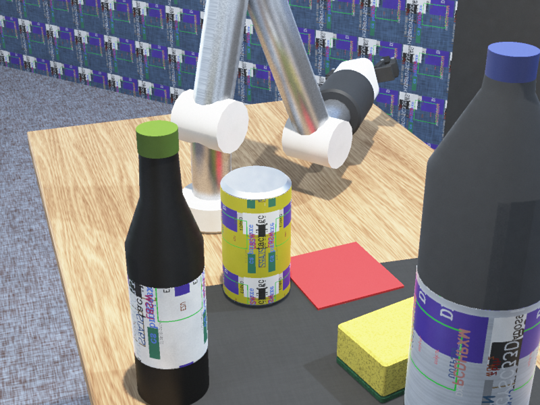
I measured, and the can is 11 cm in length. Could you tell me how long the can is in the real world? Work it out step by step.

Actual size = 11.0 cm (given)
Answer: 11.0 cm
